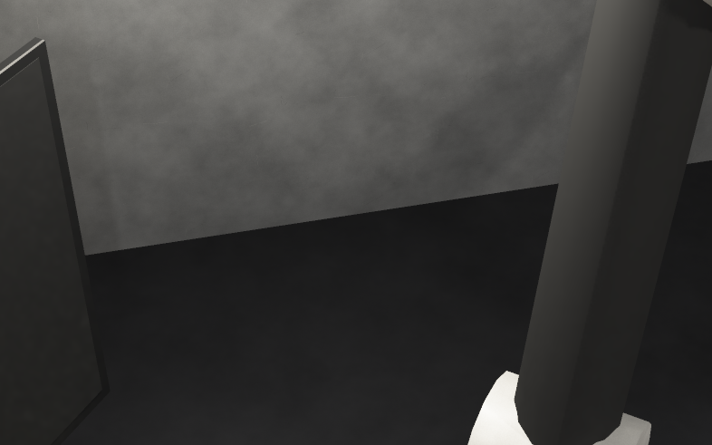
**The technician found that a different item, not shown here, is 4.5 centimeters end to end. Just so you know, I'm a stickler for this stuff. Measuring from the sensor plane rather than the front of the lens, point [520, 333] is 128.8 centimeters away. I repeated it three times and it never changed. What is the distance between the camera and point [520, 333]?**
128.8 centimeters

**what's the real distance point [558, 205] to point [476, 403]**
around 36.9 centimeters

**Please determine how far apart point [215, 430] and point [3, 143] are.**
around 43.2 centimeters

